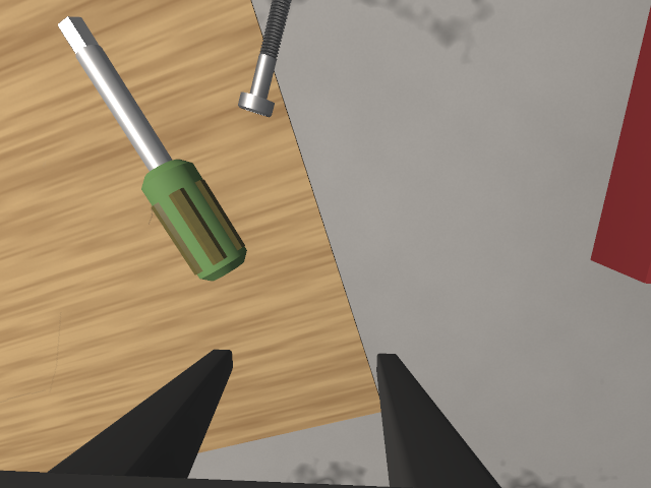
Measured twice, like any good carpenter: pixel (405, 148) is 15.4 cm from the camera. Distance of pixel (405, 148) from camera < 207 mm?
Yes
